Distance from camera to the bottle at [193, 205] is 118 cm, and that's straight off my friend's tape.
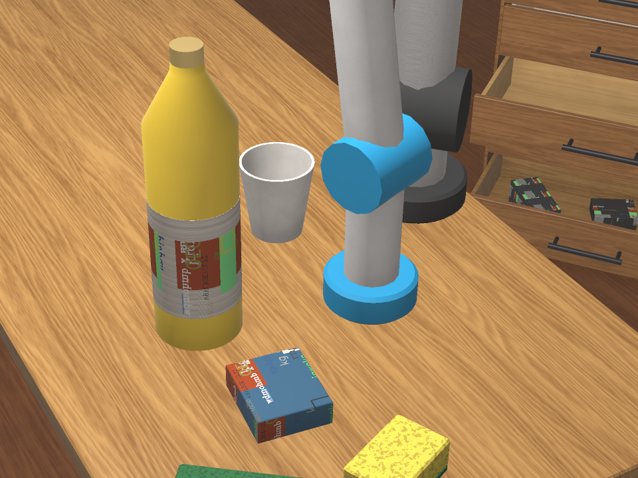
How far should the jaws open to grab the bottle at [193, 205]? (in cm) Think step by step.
Distance = 118.0 cm (as stated)
Edge pixels: (146, 195), (239, 192)
Apparent size = √((239 − 146)² + (195 − 192)²) = 93 px
Focal length ≈ 1280 px
True size = distance × apparent size ÷ focal length = 118.0 × 93 ÷ 1280 = 8.6 cm
